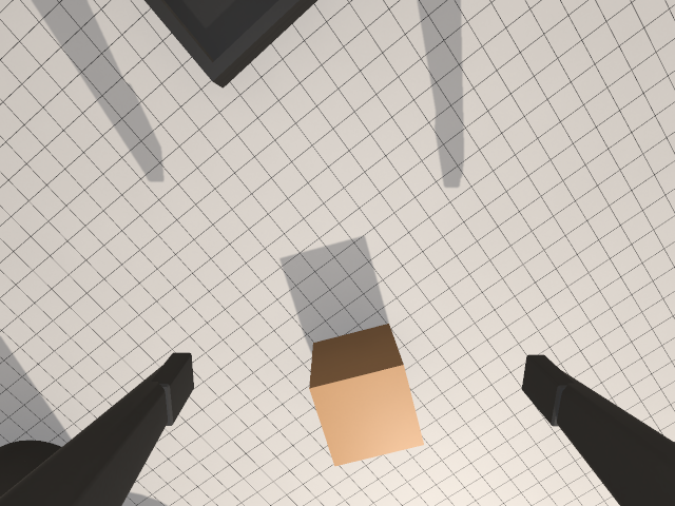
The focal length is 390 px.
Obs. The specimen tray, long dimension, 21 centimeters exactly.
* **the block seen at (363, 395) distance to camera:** 13.1 centimeters
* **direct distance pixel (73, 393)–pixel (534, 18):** 23.1 centimeters
